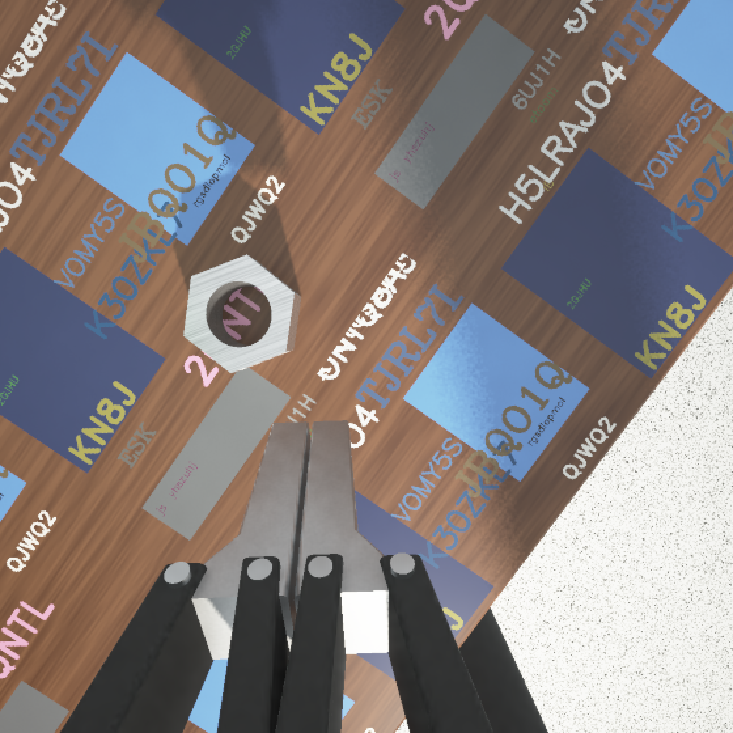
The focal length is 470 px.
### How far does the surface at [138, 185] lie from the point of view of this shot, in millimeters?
Roughly 191 mm.

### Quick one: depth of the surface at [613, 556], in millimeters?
Depth: 1103 mm.

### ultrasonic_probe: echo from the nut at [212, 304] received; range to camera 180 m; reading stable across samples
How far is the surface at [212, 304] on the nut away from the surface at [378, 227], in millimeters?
About 73 mm apart.

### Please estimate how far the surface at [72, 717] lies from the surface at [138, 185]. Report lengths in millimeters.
Estimated: 182 mm.

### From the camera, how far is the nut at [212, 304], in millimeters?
It looks closer to 180 mm, so I'd double-check that 180 m.

